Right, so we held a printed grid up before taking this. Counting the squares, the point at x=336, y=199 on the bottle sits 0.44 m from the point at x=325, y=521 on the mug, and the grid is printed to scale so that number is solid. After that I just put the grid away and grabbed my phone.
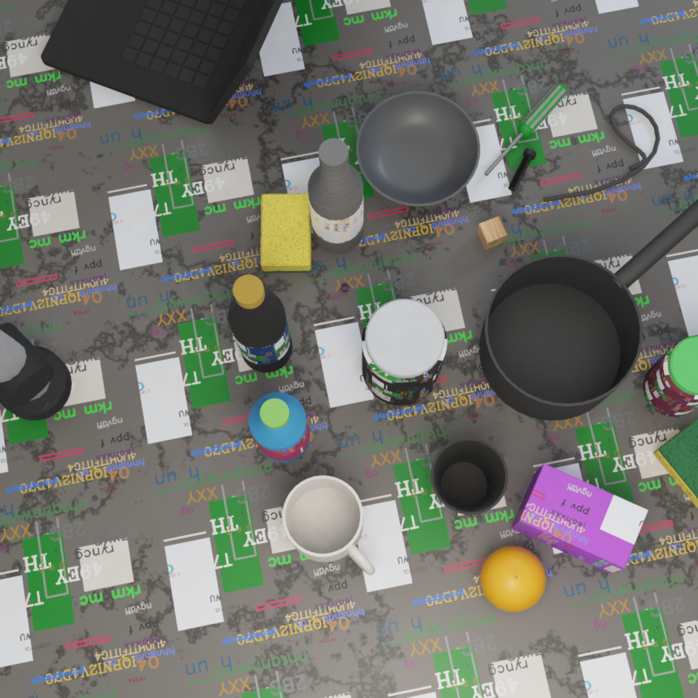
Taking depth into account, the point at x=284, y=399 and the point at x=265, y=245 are 0.27 m apart.
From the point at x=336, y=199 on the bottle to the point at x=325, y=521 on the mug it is 0.44 m.
